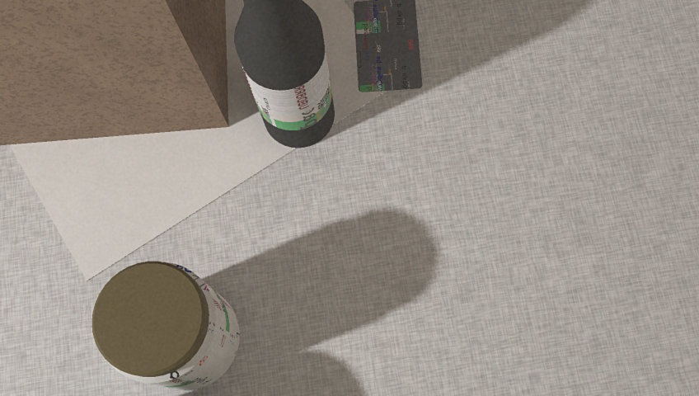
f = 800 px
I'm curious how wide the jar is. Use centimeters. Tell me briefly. roughly 7.8 cm
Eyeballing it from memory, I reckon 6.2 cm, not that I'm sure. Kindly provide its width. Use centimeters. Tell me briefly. My estimate is 7.8 cm.
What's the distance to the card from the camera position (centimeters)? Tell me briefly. The camera is 68.4 cm from the card.
